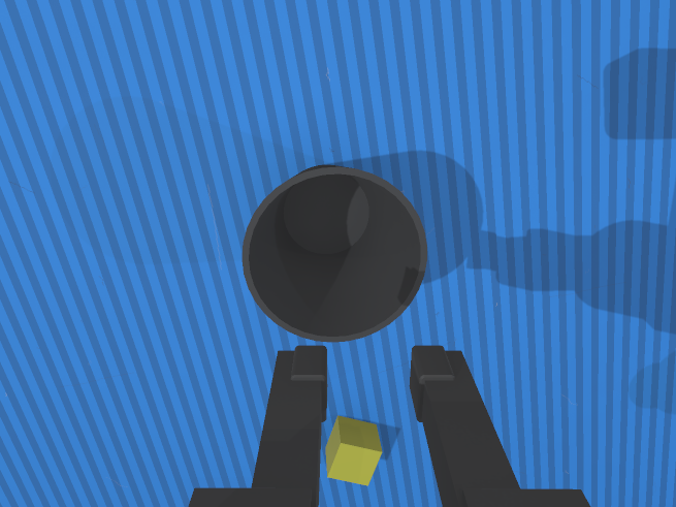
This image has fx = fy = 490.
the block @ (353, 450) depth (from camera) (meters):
0.33
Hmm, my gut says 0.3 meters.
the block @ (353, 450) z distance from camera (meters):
0.33
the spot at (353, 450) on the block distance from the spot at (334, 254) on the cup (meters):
0.13
